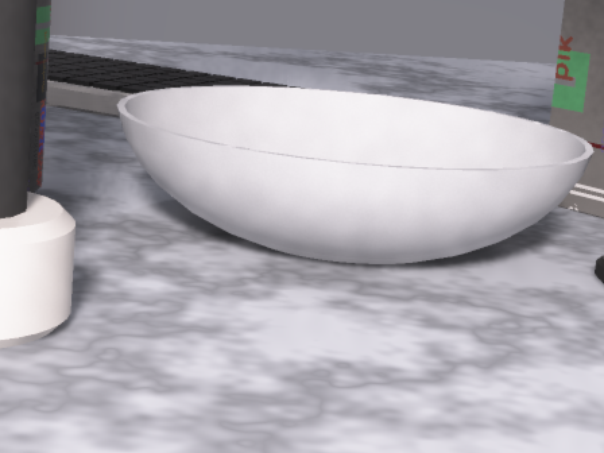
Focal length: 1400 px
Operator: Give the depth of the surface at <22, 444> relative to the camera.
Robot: About 13.1 inches
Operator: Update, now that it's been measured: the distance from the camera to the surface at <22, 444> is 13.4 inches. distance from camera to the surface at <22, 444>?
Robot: 13.4 inches
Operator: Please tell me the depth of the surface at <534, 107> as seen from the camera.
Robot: About 41.5 inches
